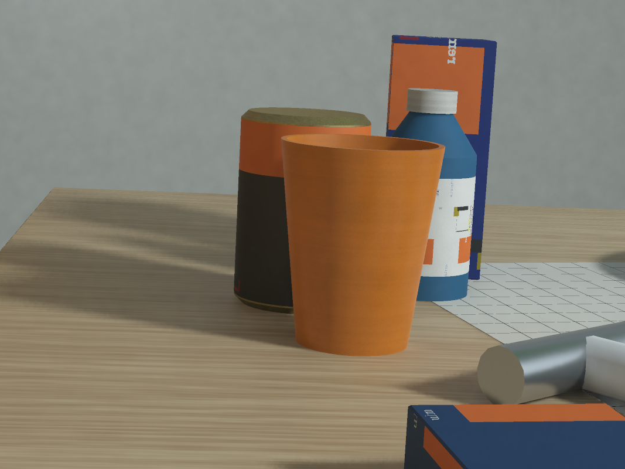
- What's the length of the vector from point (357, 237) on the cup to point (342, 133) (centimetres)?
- about 10.4 cm
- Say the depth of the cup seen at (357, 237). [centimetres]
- about 62.6 cm
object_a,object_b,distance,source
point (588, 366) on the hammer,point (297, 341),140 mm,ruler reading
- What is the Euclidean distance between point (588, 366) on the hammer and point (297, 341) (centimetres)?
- 14 cm
